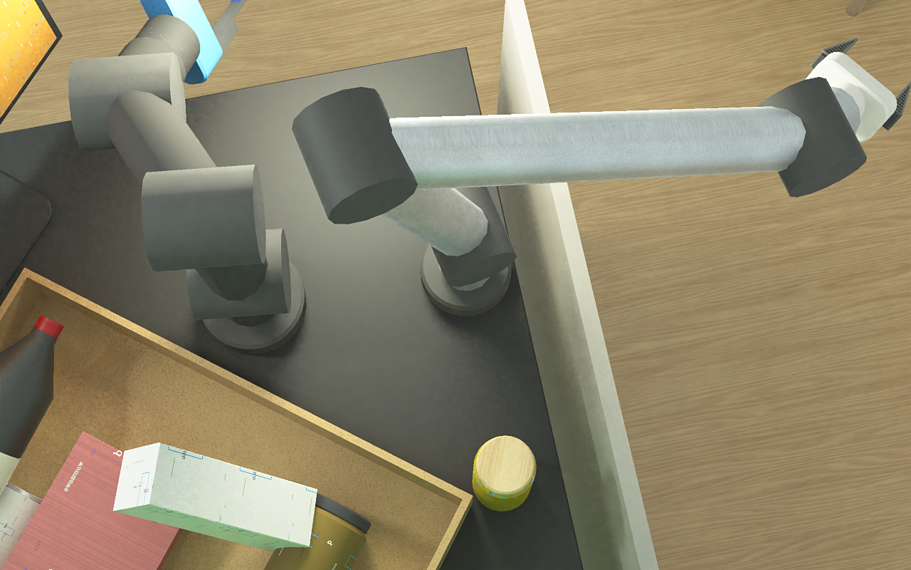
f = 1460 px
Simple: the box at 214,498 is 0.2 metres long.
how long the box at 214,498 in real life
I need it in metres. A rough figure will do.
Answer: It's 0.2 metres.
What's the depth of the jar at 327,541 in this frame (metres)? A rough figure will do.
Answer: The camera is 1.5 metres from the jar at 327,541.
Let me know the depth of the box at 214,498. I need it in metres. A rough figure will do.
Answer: Depth: 1.4 metres.
